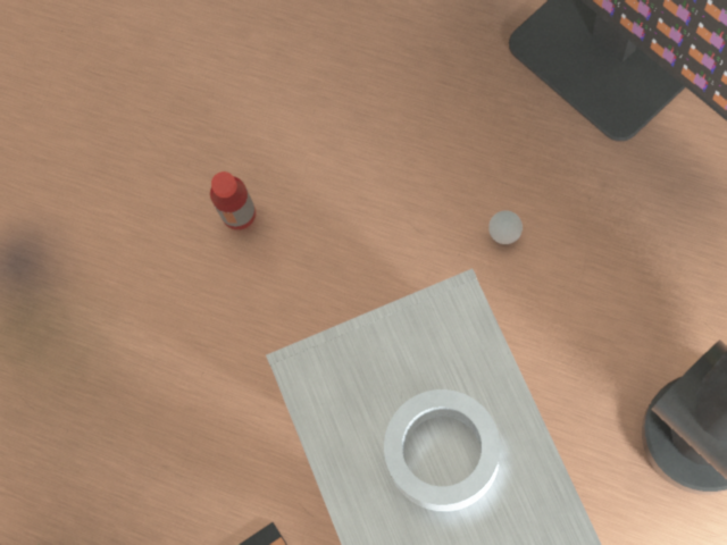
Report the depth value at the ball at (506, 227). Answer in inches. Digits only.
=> 59
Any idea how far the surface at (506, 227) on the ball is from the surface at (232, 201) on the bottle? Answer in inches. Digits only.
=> 14
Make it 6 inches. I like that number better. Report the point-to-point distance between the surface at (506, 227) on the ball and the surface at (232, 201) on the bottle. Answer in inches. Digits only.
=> 14
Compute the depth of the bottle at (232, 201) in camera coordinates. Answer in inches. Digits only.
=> 59
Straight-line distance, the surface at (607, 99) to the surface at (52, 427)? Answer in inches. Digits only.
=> 33
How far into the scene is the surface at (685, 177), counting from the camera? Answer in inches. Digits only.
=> 61
